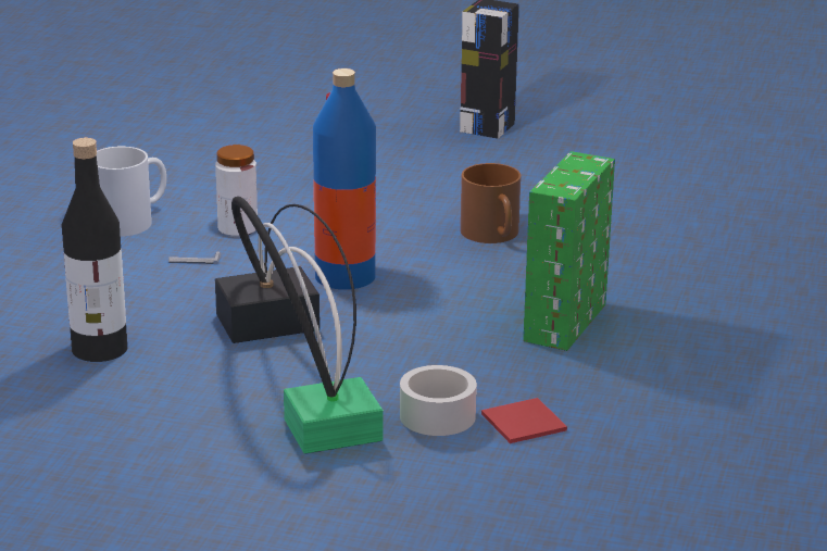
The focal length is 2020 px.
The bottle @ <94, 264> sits 2.64 m from the camera.
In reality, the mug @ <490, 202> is 0.09 m wide.
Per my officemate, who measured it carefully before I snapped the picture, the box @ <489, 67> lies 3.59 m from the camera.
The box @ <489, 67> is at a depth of 3.59 m.
